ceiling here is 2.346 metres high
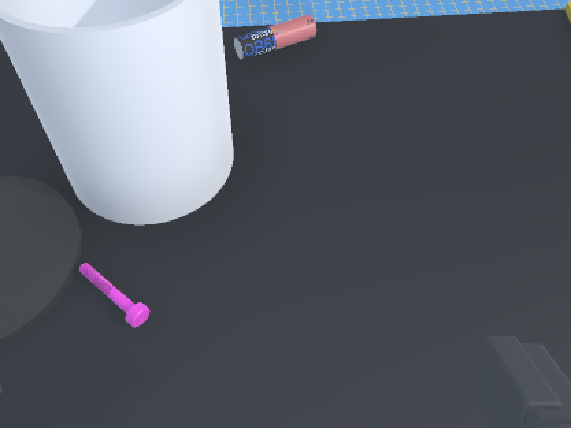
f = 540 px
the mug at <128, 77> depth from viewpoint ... 0.183 metres
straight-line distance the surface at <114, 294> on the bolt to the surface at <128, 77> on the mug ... 0.092 metres
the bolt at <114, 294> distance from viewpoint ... 0.224 metres
